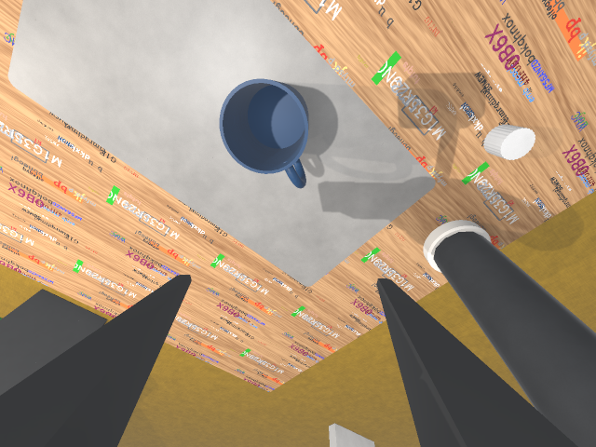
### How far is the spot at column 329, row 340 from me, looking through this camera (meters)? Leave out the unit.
0.51

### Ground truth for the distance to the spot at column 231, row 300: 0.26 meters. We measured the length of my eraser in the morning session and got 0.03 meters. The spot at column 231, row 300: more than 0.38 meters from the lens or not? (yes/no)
No.

